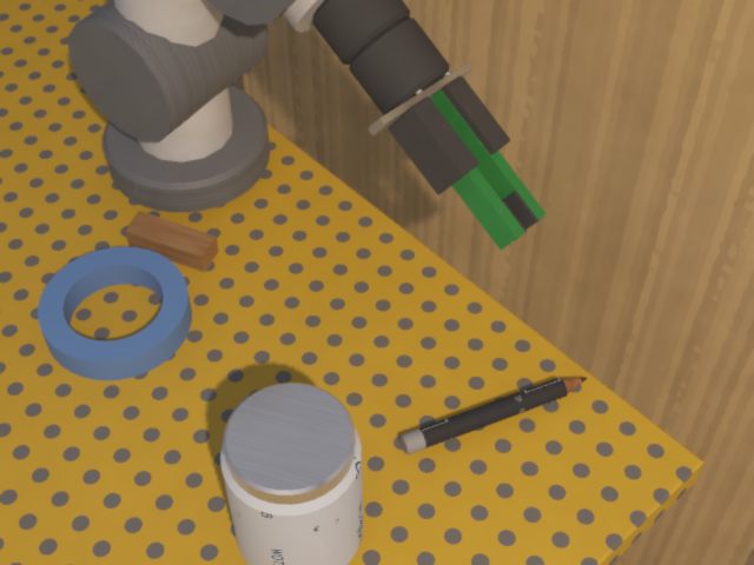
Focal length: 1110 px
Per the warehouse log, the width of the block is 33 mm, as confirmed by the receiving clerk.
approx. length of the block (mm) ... 89
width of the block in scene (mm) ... 33
